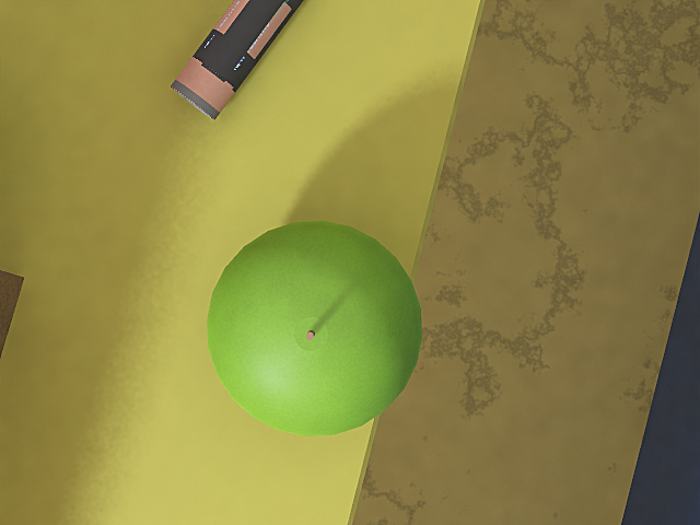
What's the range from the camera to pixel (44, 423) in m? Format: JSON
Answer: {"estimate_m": 0.389}
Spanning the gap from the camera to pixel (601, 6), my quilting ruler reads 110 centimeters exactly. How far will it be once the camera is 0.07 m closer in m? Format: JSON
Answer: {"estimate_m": 1.03}
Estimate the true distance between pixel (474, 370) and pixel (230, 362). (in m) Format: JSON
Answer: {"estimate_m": 0.8}
